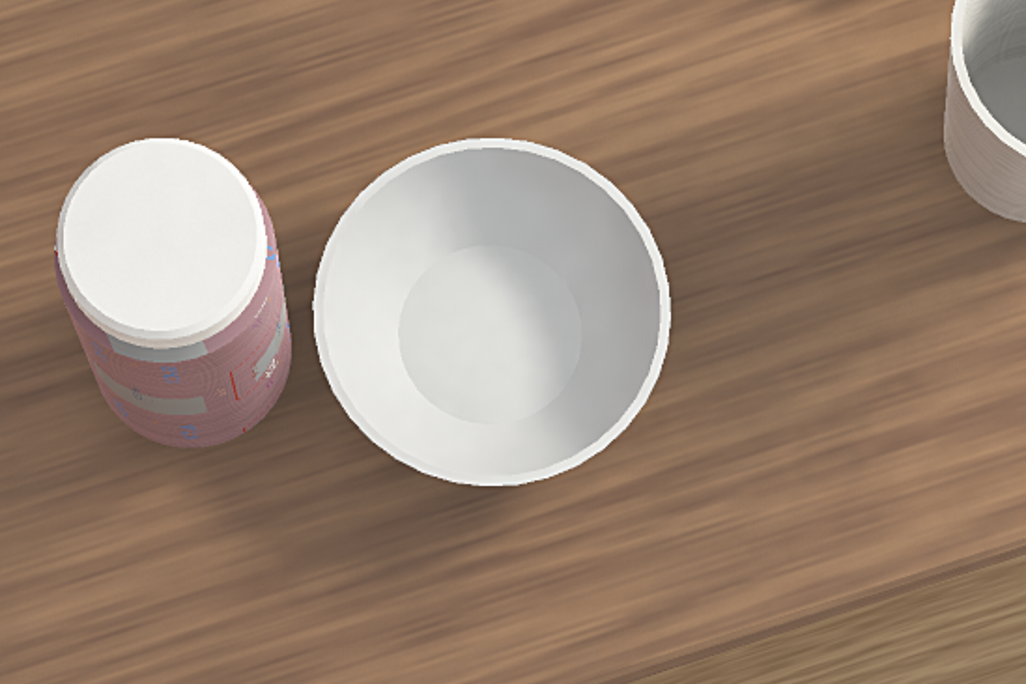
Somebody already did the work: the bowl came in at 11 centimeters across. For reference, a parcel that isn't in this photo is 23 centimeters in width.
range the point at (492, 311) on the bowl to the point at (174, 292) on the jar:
17.6 centimeters
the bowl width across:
11 centimeters
